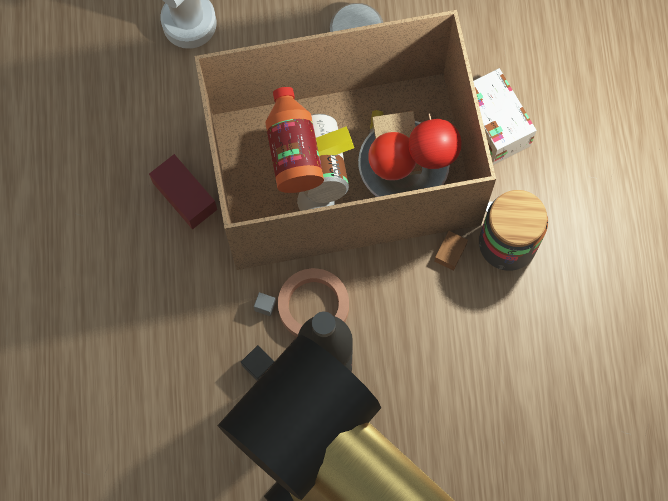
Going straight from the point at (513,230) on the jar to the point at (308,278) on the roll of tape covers 0.3 meters.
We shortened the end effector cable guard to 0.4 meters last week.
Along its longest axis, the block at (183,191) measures 0.1 meters.
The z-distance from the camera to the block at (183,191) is 2.1 meters.
